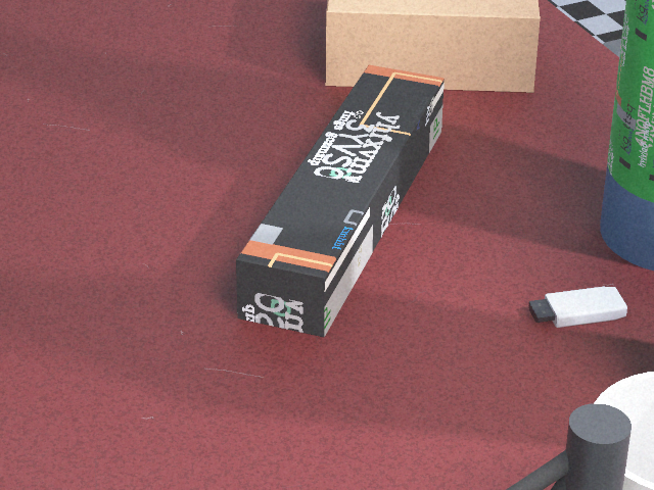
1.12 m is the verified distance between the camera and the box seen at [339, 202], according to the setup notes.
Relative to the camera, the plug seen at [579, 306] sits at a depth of 1.09 m.
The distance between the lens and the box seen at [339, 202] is 1.12 m.
